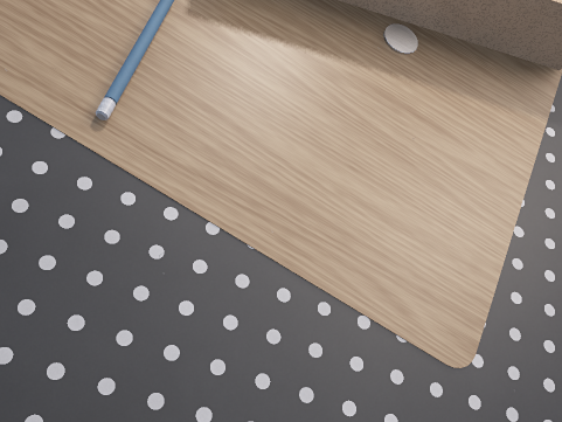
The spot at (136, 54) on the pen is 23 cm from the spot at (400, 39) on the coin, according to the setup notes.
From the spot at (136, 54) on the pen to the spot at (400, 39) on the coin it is 23 cm.
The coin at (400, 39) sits 50 cm from the camera.
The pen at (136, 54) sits 40 cm from the camera.
